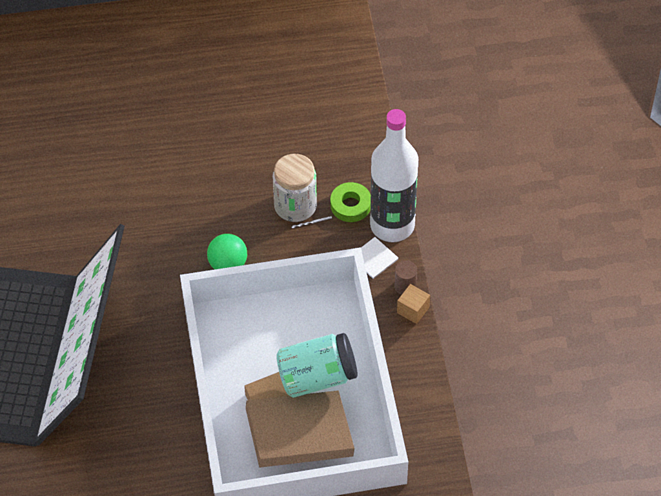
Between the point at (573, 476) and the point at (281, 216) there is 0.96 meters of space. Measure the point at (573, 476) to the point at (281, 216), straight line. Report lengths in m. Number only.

0.96

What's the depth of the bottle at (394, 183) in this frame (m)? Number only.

2.86

